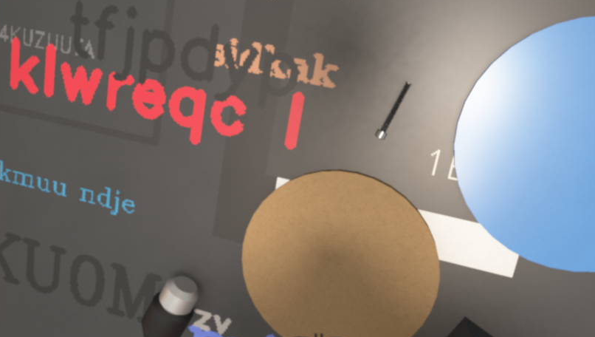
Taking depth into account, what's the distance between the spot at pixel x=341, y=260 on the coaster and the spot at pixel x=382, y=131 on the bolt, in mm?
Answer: 62 millimetres
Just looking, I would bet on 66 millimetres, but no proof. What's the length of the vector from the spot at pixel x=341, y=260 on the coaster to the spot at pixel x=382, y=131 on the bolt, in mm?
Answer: 62 millimetres
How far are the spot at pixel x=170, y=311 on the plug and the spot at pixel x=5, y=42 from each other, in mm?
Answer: 160 millimetres
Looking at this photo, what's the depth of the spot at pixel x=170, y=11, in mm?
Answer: 225 millimetres
